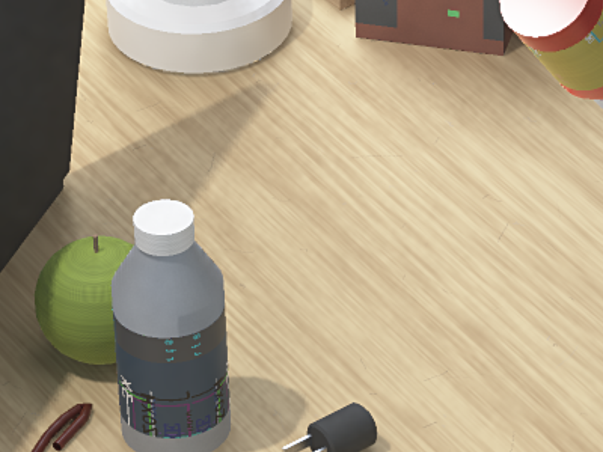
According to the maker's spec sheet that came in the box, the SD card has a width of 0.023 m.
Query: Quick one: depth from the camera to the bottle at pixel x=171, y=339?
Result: about 2.1 m
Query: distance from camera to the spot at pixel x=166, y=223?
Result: about 2 m
